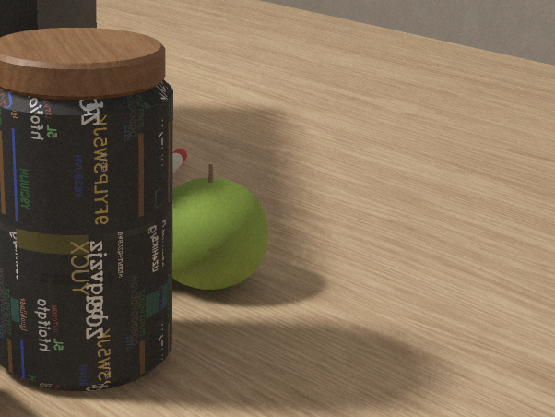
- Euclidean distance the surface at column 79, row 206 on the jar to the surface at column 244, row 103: 0.516 m.
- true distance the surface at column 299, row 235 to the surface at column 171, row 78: 0.392 m.
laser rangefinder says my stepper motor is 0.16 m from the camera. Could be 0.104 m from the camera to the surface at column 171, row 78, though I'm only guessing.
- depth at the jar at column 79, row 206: 0.506 m.
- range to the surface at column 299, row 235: 0.731 m.
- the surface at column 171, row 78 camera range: 1.085 m.
